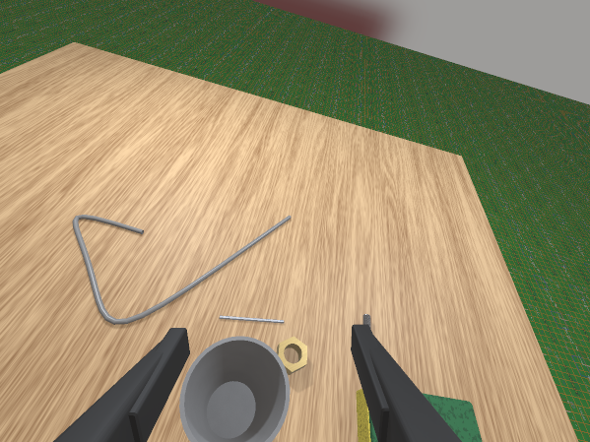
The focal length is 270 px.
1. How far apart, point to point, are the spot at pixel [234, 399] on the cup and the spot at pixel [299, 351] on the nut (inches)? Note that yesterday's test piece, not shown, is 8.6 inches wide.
3.2
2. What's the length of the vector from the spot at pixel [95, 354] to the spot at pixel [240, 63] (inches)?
101.9
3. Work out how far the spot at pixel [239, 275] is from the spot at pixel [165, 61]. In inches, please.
92.9
